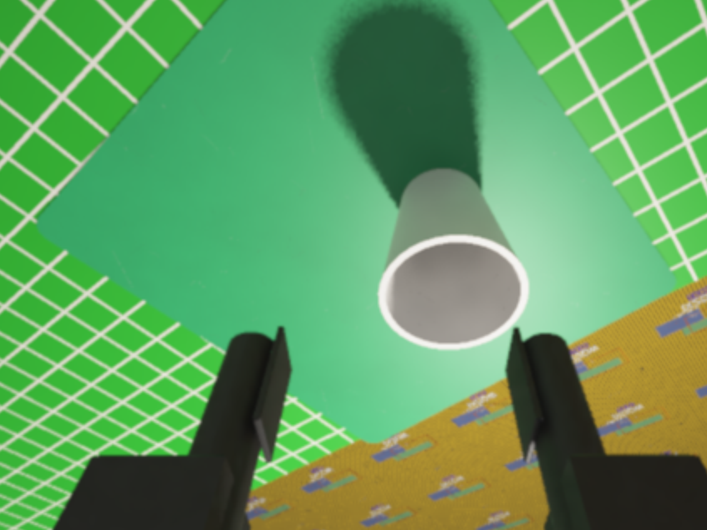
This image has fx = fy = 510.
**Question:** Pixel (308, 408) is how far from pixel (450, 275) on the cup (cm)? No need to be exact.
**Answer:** ~21cm

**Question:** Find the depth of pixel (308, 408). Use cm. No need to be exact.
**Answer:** ~43cm

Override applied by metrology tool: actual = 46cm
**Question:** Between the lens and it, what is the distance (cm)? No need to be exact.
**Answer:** 46cm

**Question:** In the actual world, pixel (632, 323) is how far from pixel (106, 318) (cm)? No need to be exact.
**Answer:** ~157cm

